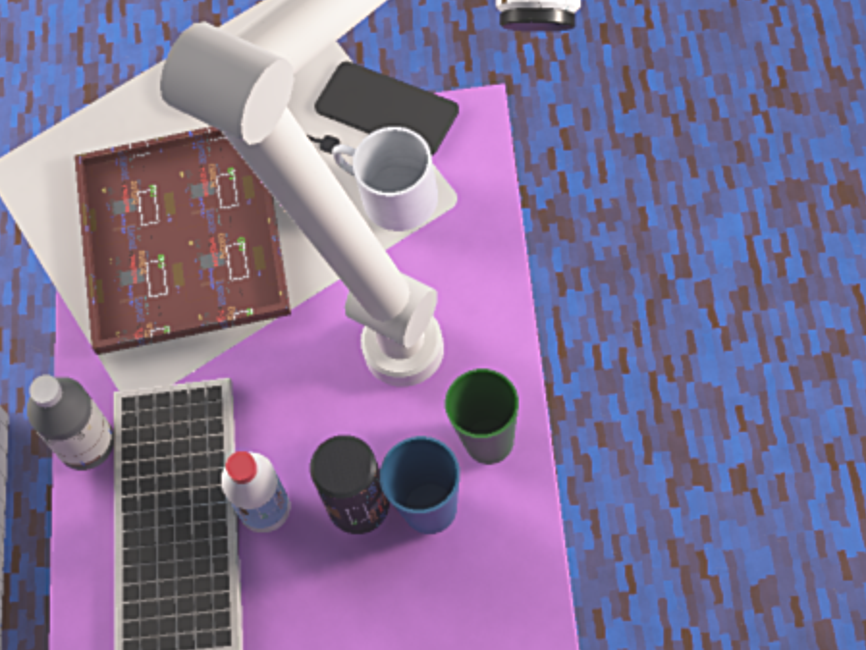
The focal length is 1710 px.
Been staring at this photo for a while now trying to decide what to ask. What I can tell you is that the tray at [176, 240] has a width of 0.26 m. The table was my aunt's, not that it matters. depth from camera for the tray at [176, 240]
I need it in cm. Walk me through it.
True size ≈ 26.0 cm (as stated)
Edge pixels: (83, 255), (275, 215)
Size in pixels = √((275 − 83)² + (255 − 215)²) = 196 px
Depth = focal length × true size ÷ size in pixels = 1710 × 26.0 ÷ 196 = 226.8 cm
